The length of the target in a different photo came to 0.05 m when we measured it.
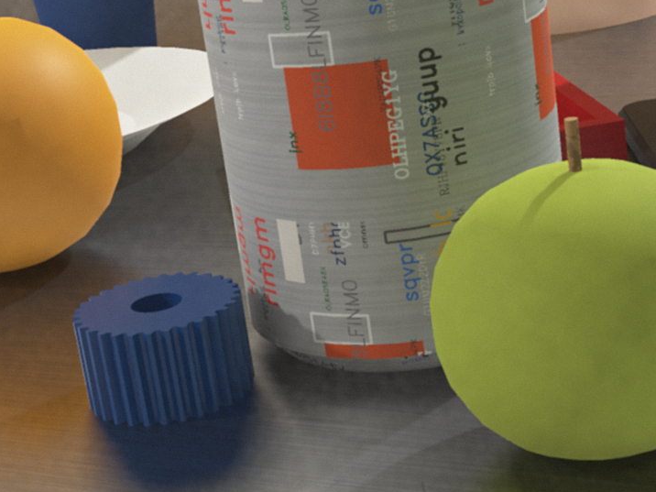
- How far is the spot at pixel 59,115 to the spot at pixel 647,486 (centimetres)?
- 21.4 centimeters
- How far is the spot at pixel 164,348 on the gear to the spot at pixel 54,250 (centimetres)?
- 12.3 centimeters
